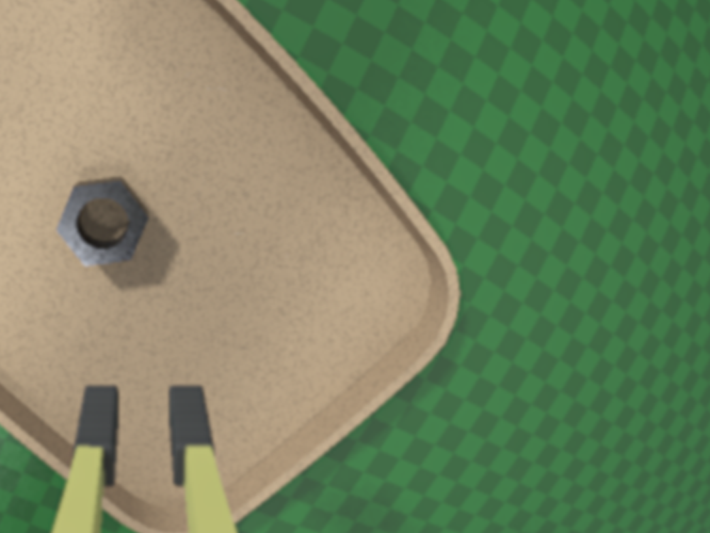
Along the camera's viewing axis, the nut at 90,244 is 18 centimetres out.
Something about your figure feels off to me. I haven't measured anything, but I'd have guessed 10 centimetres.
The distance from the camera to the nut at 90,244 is 18 centimetres.
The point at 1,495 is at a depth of 21 centimetres.
